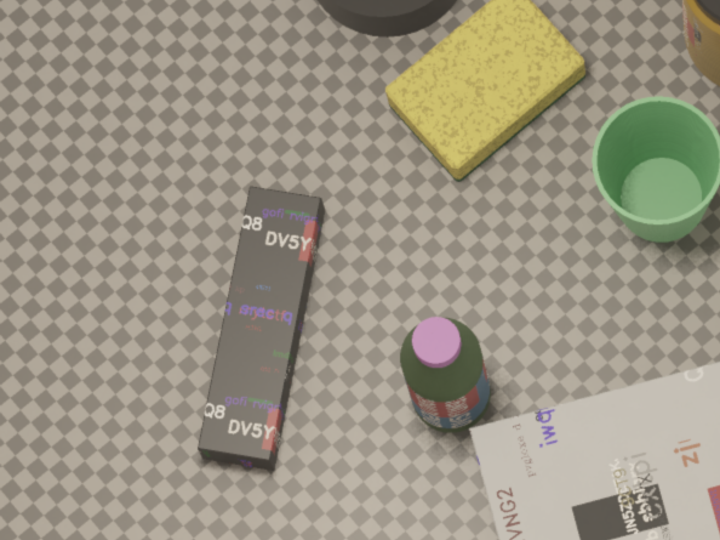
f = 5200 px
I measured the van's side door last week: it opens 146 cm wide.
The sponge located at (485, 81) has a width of 8 cm.
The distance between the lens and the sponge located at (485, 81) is 344 cm.
